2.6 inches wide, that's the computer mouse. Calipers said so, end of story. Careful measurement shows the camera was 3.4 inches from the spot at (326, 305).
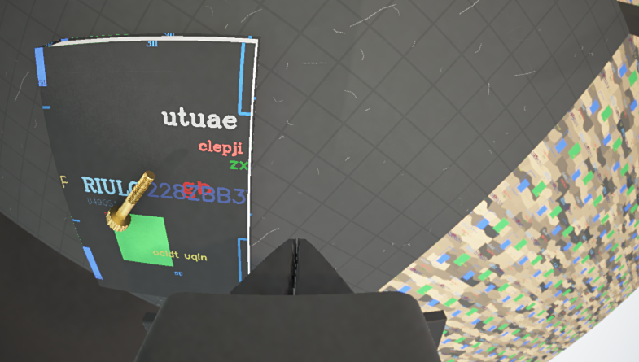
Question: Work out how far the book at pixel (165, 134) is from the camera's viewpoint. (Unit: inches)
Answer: 7 inches.

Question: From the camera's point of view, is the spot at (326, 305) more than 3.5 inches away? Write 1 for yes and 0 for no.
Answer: 0

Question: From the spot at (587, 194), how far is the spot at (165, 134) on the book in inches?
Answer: 75.4 inches.

